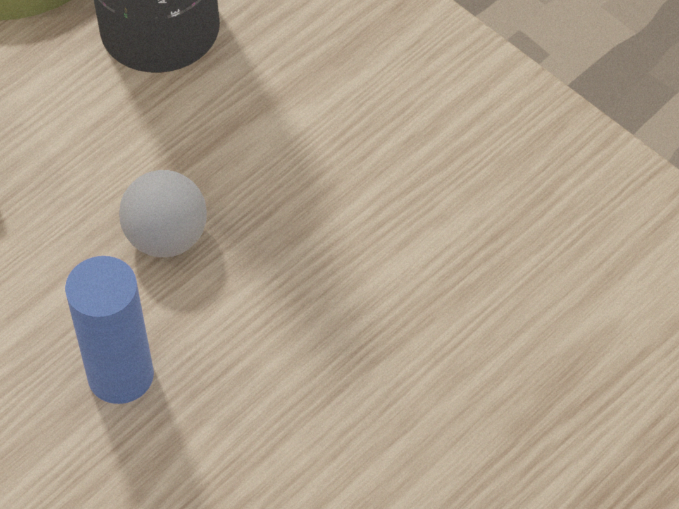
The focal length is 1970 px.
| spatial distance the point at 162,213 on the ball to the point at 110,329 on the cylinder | 8.2 cm |
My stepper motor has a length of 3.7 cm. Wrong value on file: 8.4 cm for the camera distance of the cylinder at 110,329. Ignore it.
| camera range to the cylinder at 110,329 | 81.5 cm |
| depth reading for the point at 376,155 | 93.9 cm |
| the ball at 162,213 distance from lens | 87.9 cm |
